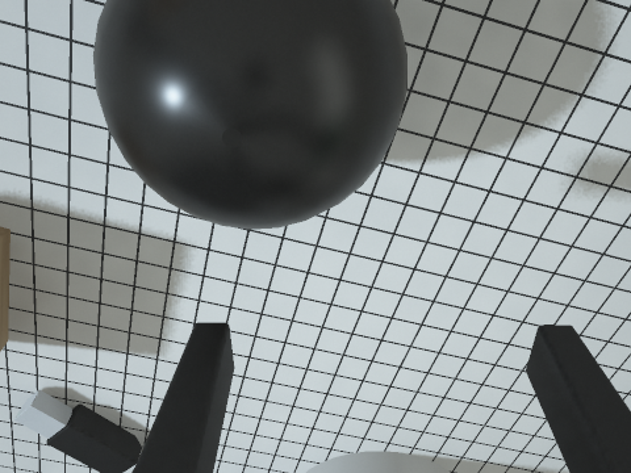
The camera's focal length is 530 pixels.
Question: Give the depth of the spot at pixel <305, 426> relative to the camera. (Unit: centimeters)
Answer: The spot at pixel <305, 426> sits about 23.6 centimeters away.

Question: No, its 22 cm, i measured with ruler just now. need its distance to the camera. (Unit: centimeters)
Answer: I'll go with the given 22 centimeters.

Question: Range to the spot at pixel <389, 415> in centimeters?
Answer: The camera is 21.5 centimeters from the spot at pixel <389, 415>.

